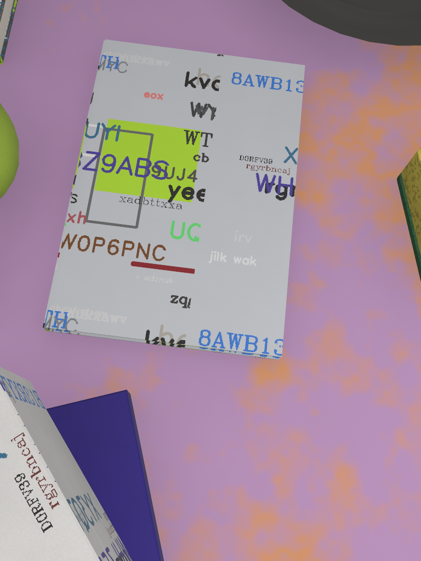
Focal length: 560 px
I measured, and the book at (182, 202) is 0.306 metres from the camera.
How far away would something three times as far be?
Going by the figure you gave, it's 0.918 metres.

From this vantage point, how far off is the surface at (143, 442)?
The depth is 0.277 metres.

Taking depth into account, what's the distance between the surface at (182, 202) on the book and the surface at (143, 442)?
I get 0.126 metres.

